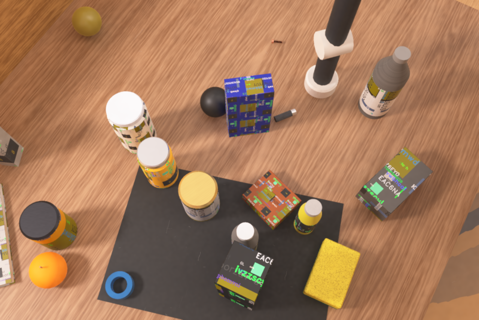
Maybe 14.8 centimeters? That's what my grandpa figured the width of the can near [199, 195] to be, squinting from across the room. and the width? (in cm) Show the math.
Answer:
Depth ≈ 88.8 cm
Edge pixels: (182, 202), (217, 188)
Apparent size = √((217 − 182)² + (202 − 188)²) = 38 px
Focal length ≈ 480 px
Physical size = depth × apparent size ÷ focal length = 88.8 × 38 ÷ 480 = 7.0 cm
